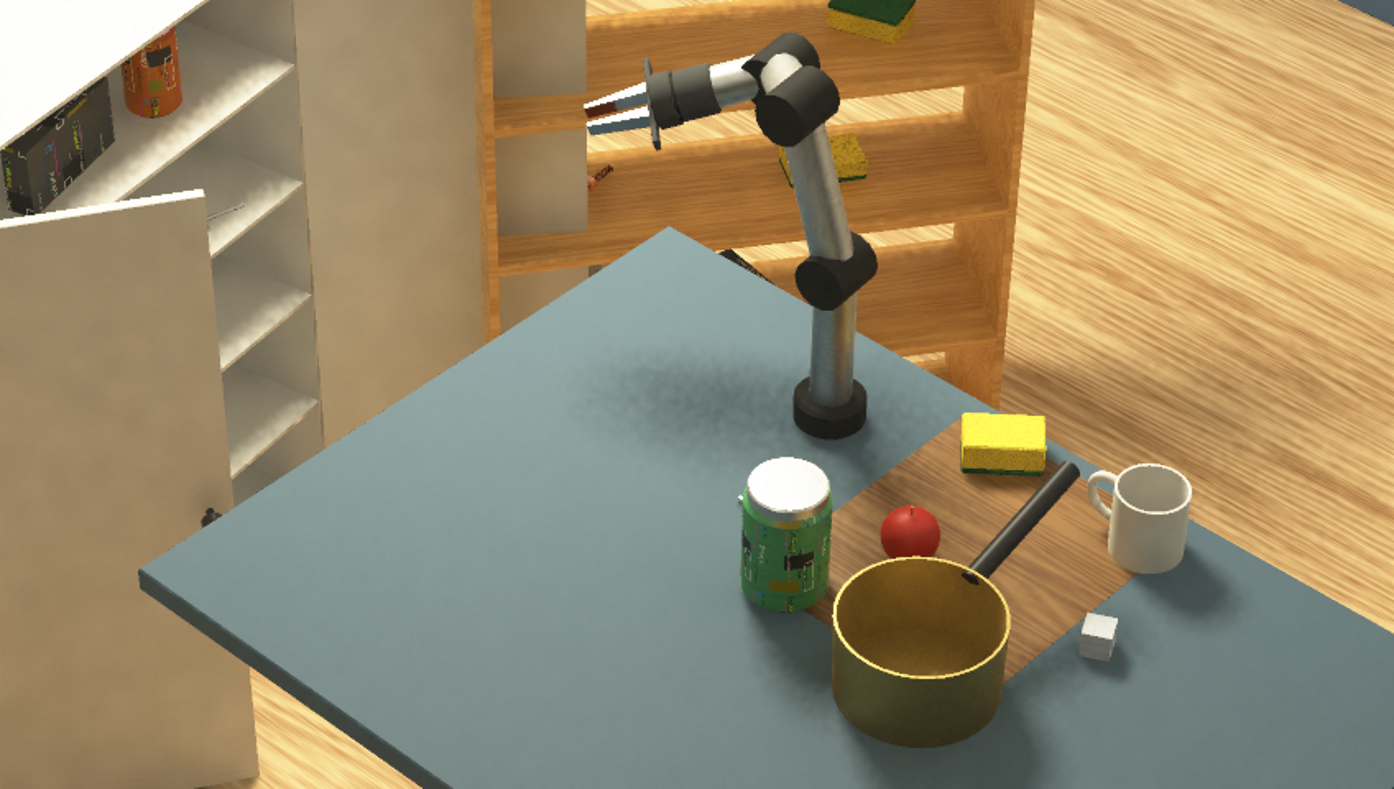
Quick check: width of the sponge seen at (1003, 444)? Around 0.3 ft
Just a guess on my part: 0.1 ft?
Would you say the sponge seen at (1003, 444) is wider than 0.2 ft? Yes
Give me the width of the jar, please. Around 0.3 ft
